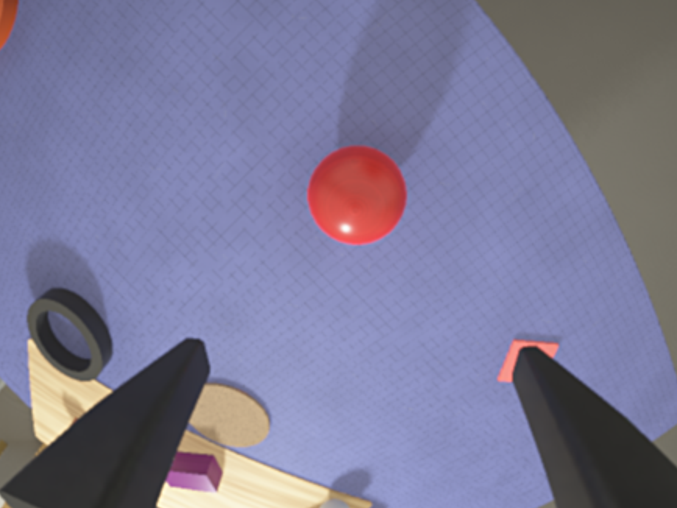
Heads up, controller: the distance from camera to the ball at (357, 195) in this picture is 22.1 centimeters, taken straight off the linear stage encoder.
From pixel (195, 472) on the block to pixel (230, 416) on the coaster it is 9.5 centimeters.
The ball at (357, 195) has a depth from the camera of 22.1 centimeters.
